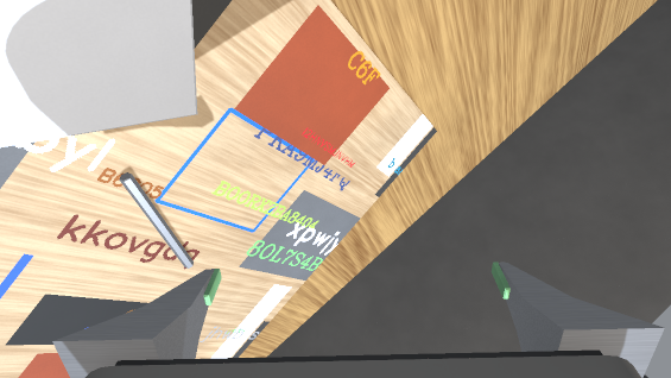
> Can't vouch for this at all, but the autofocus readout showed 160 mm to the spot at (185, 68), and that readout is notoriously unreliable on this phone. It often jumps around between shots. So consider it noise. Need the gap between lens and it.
Roughly 137 mm
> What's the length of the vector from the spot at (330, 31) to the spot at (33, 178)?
Roughly 130 mm
